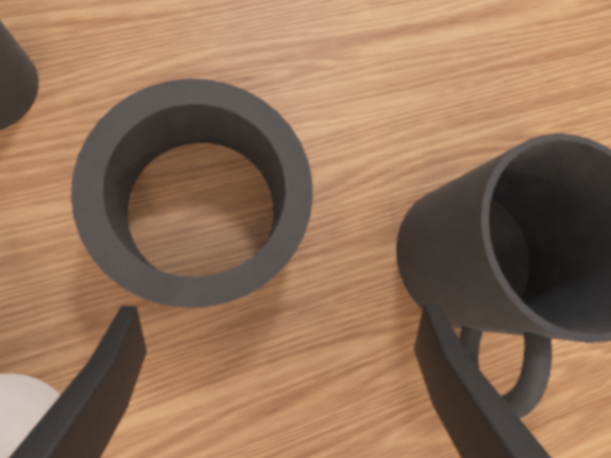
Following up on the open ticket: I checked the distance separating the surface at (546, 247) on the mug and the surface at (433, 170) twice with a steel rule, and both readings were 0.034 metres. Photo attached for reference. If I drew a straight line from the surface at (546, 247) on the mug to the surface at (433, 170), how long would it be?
0.034 metres.

